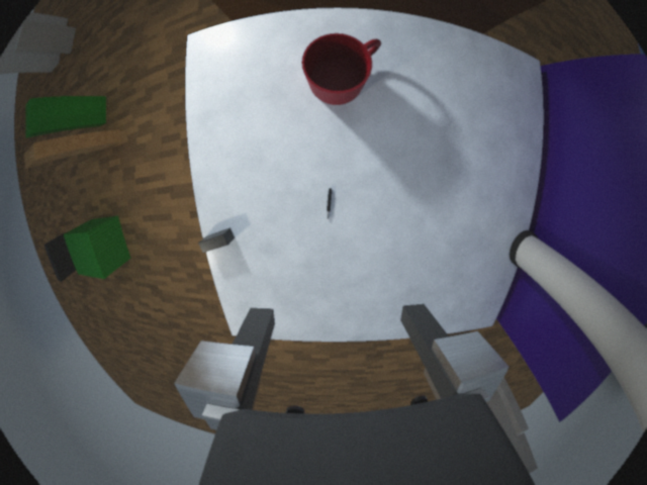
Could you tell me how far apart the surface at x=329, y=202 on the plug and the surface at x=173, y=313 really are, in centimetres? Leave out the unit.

188.8

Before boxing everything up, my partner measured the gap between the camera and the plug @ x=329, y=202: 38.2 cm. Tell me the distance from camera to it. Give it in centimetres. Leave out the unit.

38.2

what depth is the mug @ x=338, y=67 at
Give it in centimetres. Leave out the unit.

29

